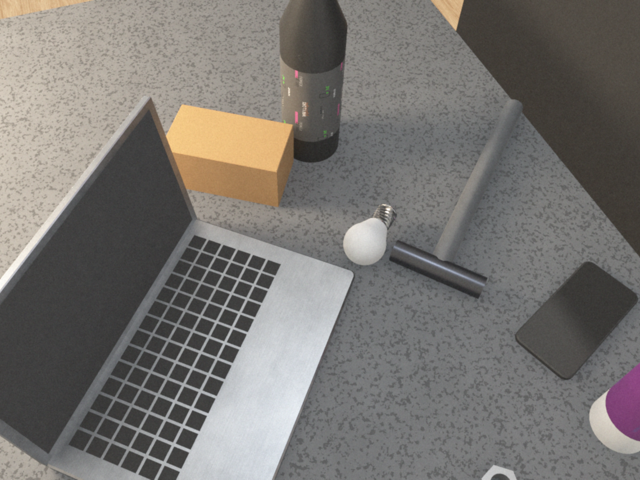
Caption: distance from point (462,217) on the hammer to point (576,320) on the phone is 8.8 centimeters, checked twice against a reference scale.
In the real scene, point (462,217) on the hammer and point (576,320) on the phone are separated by 8.8 centimeters, point to point.
